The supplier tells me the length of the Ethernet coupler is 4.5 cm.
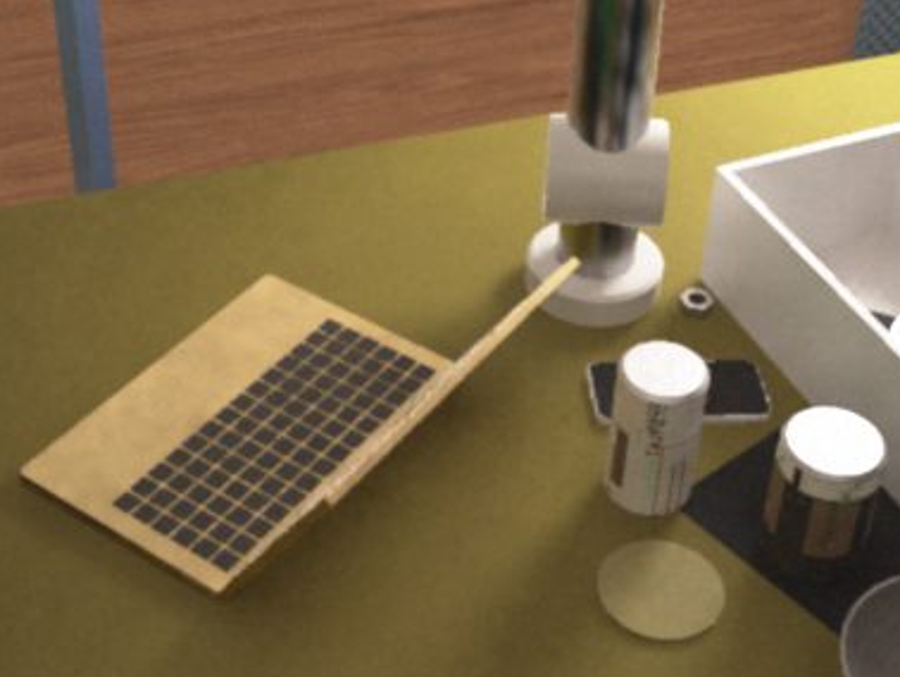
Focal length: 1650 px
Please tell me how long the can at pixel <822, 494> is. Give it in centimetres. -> 12.4 cm
